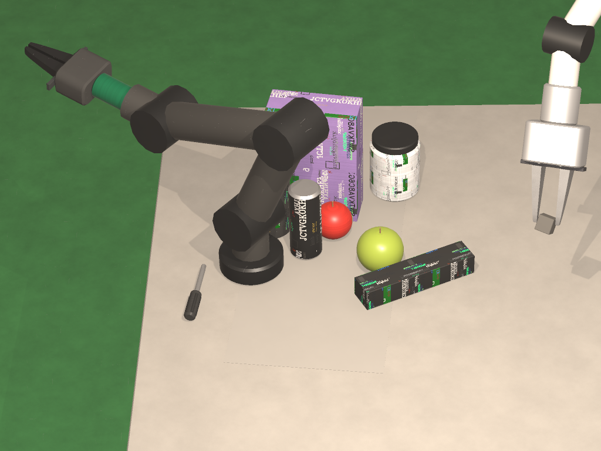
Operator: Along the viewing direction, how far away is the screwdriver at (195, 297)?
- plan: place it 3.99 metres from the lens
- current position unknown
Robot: Seen from the camera, the screwdriver at (195, 297) lies at a depth of 3.02 metres.
